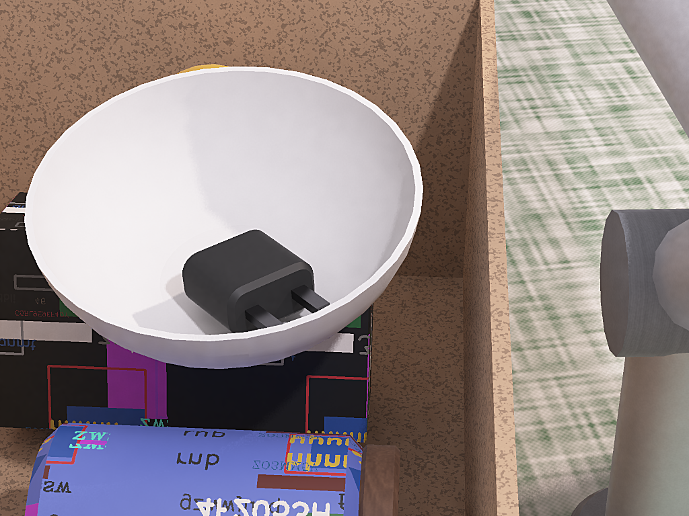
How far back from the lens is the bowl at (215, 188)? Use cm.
In camera coordinates, the bowl at (215, 188) has a depth of 74.1 centimetres.
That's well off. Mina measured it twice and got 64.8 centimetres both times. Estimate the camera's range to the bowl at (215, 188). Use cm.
In camera coordinates, the bowl at (215, 188) has a depth of 64.8 centimetres.
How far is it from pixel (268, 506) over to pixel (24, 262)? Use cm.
A string stretched from pixel (268, 506) to pixel (24, 262) would measure 16.1 centimetres.
